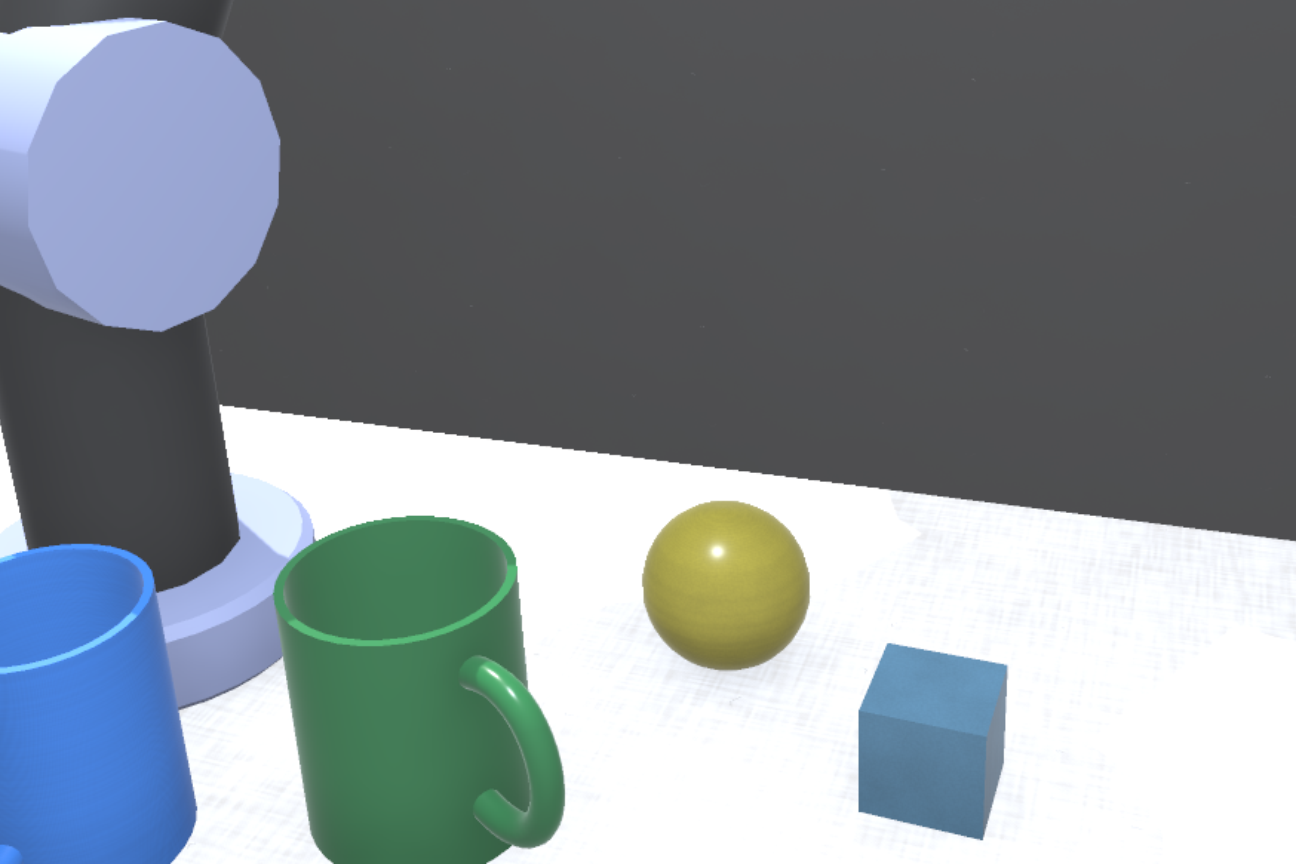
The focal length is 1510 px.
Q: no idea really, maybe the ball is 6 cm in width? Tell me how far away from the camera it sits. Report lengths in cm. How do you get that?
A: Actual span: about 5.7 cm
Endpoints: (666, 525), (785, 645)
Span in pixels = sqrt((785 - 666)^2 + (645 - 525)^2) = 169 px
Depth = focal length * actual span / span in pixels = 1510 * 5.7 / 169 = 50.9 cm
